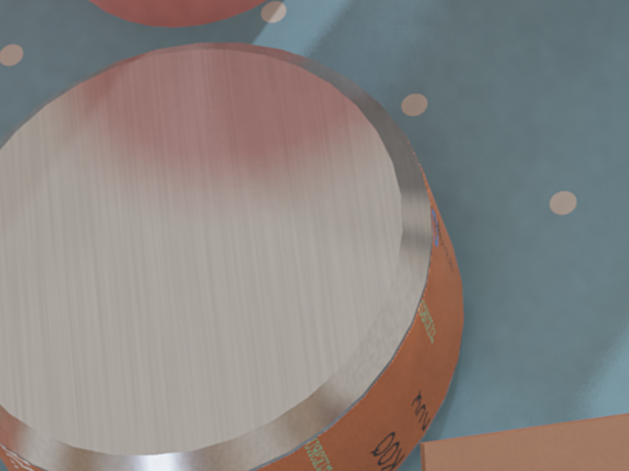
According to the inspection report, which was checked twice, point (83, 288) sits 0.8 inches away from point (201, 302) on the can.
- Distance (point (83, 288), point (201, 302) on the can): 0.8 inches
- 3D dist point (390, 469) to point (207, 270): 1.7 inches
